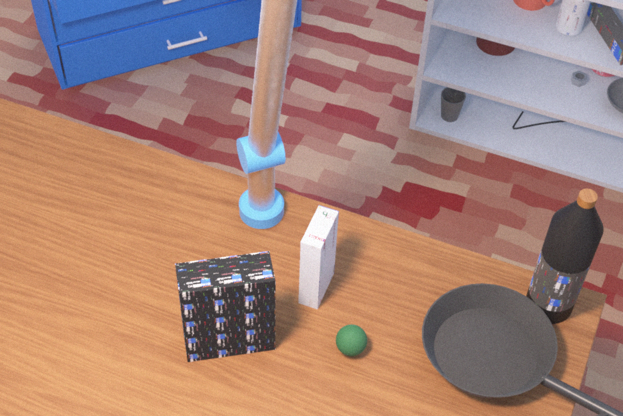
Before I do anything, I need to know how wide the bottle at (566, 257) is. 0.08 meters.
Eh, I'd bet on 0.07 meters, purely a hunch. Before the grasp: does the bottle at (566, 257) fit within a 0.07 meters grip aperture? No.
